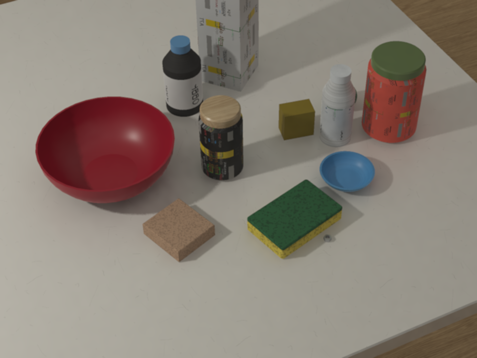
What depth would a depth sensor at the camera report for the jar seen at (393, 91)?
1.27 m

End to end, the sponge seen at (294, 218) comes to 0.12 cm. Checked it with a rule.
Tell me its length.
0.12 cm can't be right. It looks like about 0.12 m.

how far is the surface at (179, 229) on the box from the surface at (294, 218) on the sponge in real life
0.16 m

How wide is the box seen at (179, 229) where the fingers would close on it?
0.08 m

